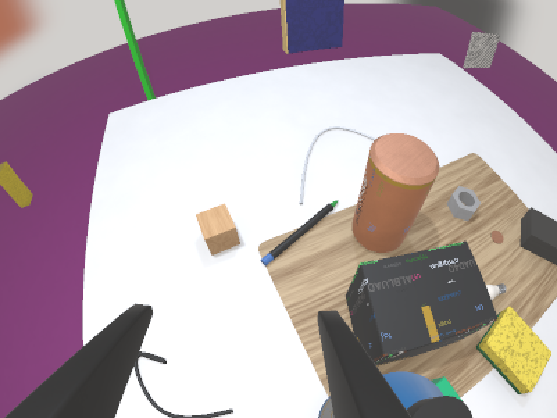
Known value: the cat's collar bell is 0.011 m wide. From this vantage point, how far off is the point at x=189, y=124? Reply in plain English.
Approximately 0.487 m.
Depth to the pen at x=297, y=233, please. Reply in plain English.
Maybe 0.333 m.
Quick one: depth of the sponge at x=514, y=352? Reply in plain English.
Depth: 0.213 m.
